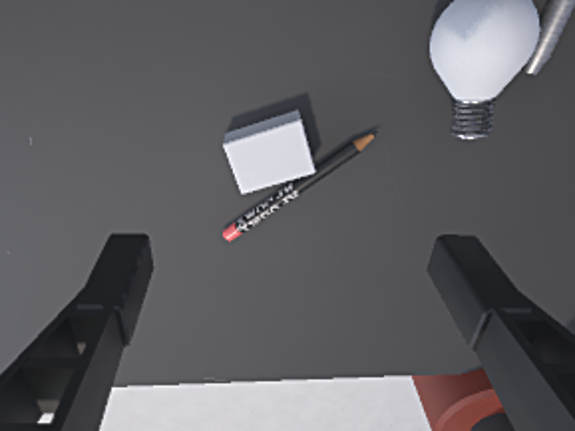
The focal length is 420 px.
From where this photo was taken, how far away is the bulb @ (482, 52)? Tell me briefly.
Roughly 6.7 inches.
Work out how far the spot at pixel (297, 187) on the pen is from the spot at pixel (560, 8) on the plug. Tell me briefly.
That's roughly 5.2 inches.
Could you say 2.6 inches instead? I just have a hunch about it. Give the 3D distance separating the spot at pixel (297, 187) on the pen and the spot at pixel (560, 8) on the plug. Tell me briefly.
Straight line: 5.2 inches.
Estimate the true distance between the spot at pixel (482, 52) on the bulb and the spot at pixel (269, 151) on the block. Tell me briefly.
They're about 3.7 inches apart.
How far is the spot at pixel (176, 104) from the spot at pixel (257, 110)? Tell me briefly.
Around 1.6 inches.
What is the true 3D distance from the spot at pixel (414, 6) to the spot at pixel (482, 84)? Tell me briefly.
Just about 1.9 inches.
